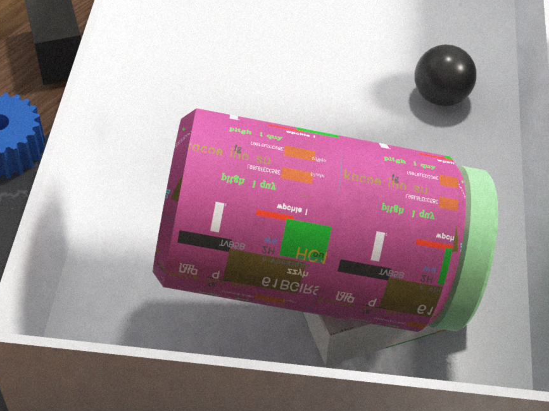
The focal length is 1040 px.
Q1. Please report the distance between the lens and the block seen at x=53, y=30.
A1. Somewhere near 63.7 centimeters.

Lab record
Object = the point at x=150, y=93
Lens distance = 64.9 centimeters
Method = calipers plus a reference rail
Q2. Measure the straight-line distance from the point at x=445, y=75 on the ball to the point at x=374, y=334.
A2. Straight line: 17.9 centimeters.

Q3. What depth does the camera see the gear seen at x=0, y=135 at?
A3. 59.9 centimeters from the camera.

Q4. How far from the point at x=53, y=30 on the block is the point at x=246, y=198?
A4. I get 25.1 centimeters.

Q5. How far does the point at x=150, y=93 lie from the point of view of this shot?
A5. It's 64.9 centimeters.

